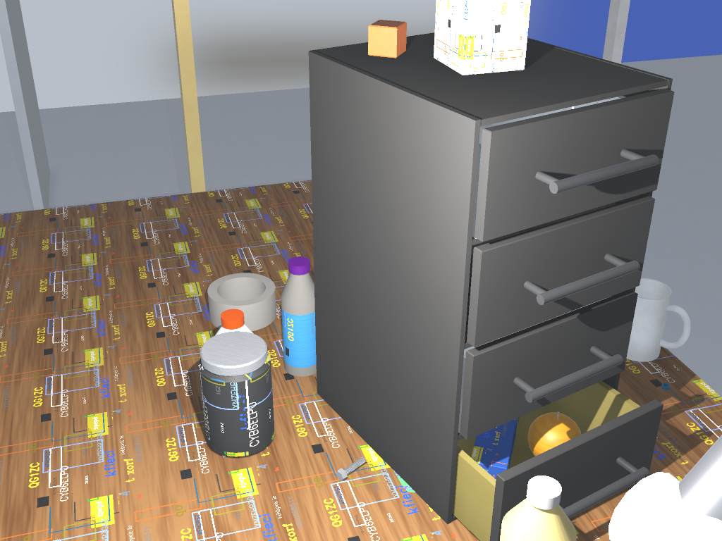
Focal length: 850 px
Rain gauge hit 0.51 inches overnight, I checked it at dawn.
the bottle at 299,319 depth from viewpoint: 46 inches
